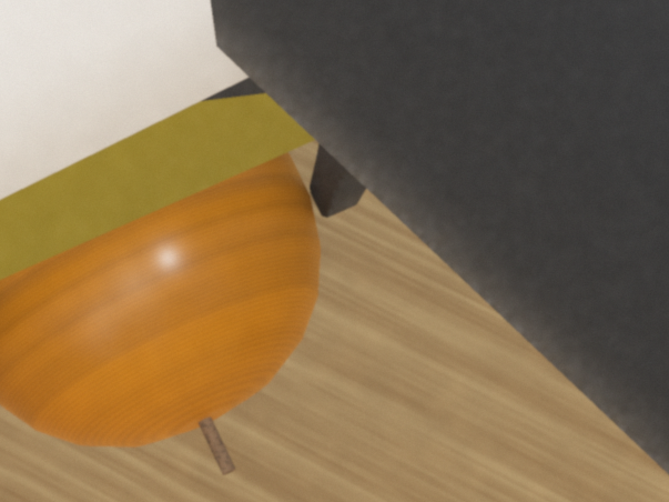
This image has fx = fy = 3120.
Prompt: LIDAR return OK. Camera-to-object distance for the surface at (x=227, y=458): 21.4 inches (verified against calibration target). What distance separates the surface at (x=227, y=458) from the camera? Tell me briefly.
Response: From what you told me, 21.4 inches.

